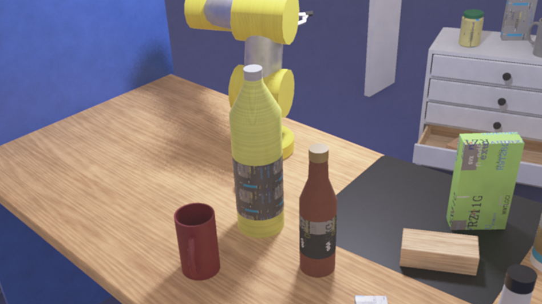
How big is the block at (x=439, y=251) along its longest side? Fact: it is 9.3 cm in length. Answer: 9.3 cm.
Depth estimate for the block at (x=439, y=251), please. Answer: 77.2 cm.
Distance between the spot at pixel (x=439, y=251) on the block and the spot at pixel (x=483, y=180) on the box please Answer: 11.8 cm.
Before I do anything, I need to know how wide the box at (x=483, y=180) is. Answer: 8 cm.
